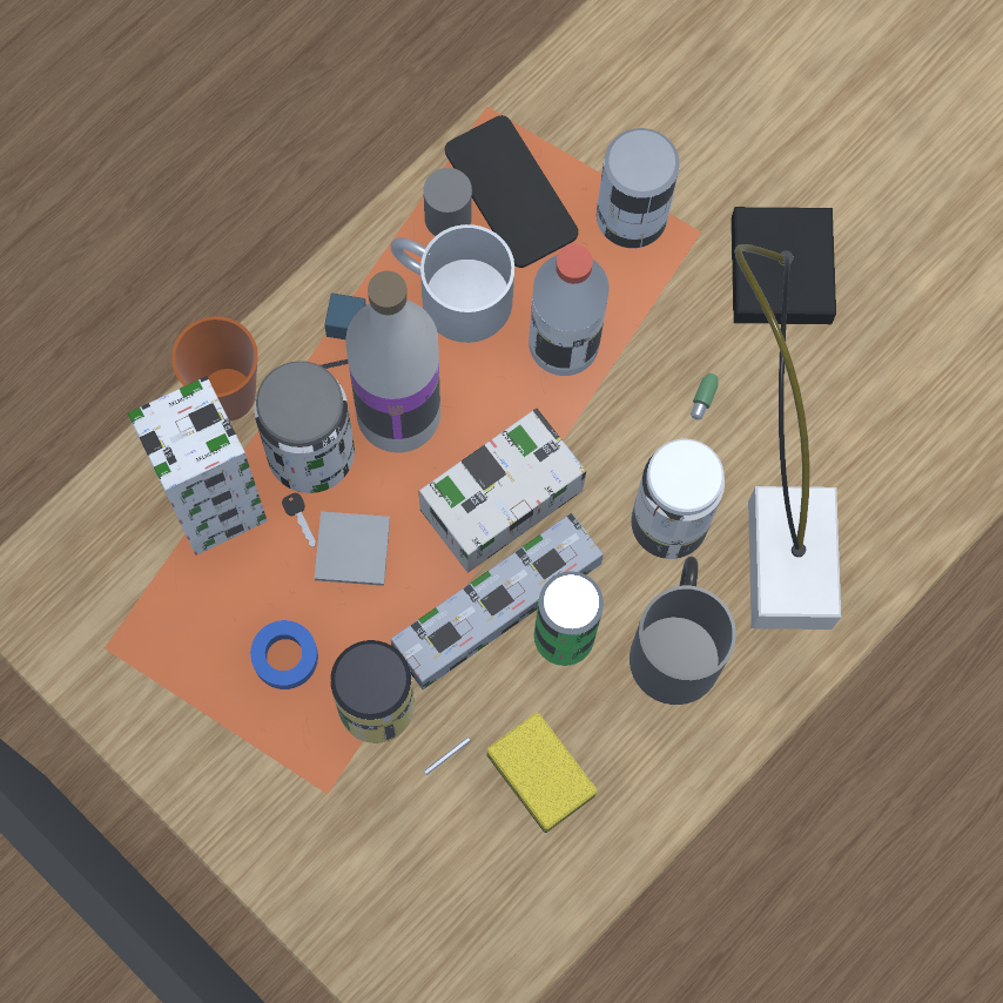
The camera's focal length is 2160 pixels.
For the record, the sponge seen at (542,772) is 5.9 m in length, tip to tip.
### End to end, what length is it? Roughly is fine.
Roughly 0.1 m. The 5.9 m figure must have the wrong number or unit.

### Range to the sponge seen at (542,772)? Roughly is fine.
About 1.8 m

